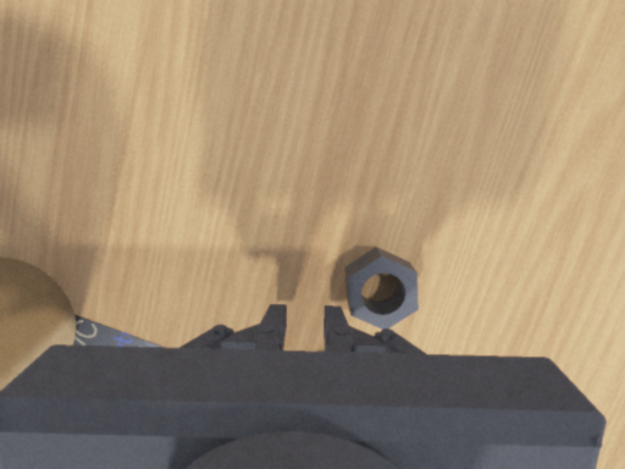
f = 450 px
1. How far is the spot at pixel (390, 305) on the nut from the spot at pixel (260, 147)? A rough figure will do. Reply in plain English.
8 cm or so.
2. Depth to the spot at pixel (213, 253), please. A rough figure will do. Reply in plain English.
I'd say 18 cm.
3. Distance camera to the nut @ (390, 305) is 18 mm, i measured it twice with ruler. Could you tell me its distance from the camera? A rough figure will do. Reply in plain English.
It looks closer to 18 cm, so I'd double-check that 18 mm.
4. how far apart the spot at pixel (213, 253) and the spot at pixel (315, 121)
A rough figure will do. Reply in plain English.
They're about 6 cm apart.
